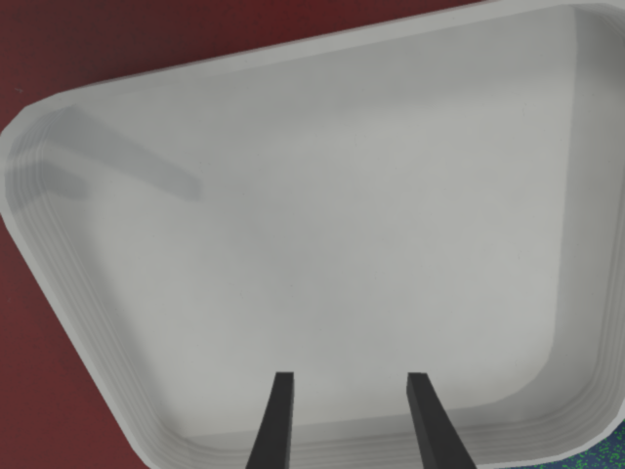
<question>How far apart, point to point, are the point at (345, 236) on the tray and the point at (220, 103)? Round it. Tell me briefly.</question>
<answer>Roughly 8 cm.</answer>
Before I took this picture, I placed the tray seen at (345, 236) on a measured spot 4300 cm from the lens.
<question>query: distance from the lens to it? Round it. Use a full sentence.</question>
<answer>Roughly 19 cm. The 4300 cm figure must have the wrong number or unit.</answer>
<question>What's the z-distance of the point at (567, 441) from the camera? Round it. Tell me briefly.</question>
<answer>Roughly 22 cm from the viewpoint.</answer>
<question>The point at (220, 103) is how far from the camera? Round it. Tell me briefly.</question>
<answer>I'd estimate 17 cm.</answer>
